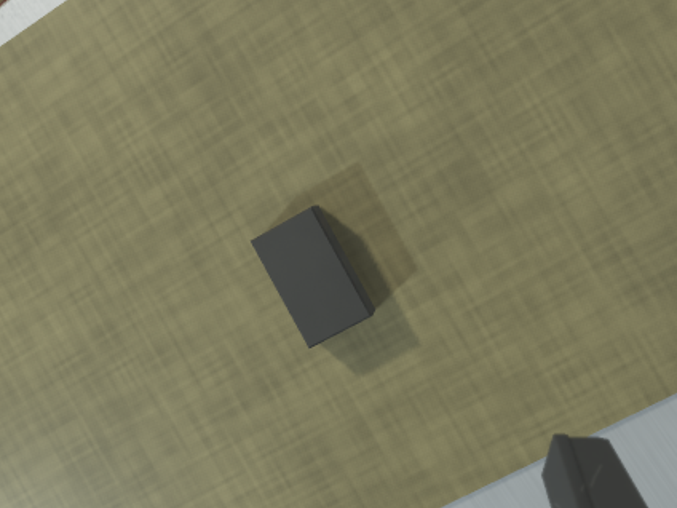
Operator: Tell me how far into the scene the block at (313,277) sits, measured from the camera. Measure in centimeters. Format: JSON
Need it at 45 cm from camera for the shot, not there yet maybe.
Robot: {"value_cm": 34.7}
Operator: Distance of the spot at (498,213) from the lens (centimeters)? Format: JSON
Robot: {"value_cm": 35.4}
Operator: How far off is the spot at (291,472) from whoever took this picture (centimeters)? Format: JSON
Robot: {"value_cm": 37.5}
